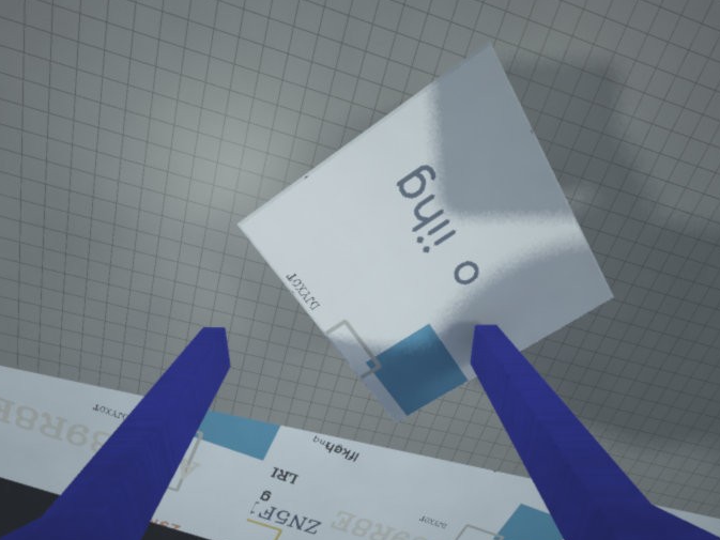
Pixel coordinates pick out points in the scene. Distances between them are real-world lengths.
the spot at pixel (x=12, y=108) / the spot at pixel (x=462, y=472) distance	264 mm
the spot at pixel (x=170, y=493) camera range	197 mm
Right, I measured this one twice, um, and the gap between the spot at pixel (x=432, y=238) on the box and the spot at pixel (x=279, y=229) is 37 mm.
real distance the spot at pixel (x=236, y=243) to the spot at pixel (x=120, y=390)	96 mm
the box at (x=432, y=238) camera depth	89 mm
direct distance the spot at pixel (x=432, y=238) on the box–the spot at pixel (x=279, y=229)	37 mm
